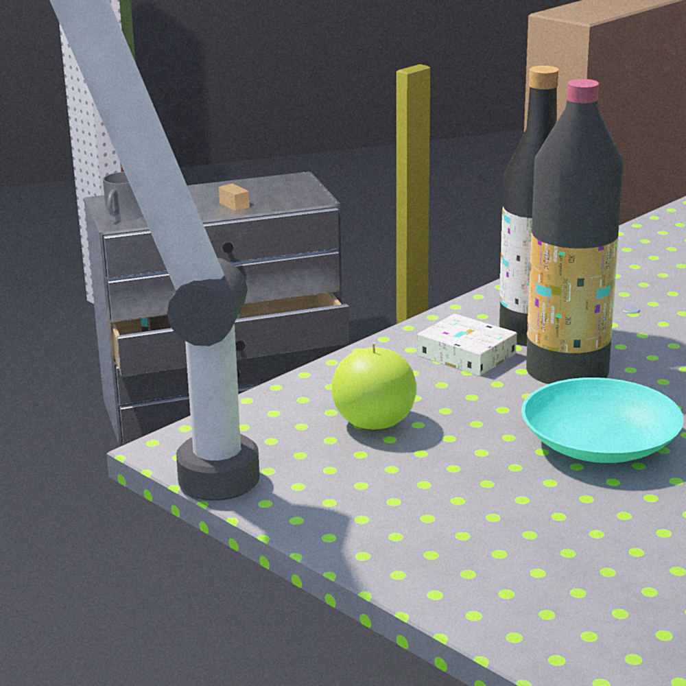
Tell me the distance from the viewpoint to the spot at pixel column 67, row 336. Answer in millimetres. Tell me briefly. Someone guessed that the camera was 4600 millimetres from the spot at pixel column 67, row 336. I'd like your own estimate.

It's roughly 3688 millimetres from the lens.

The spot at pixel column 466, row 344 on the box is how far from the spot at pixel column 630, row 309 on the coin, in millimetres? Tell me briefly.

246 millimetres or so.

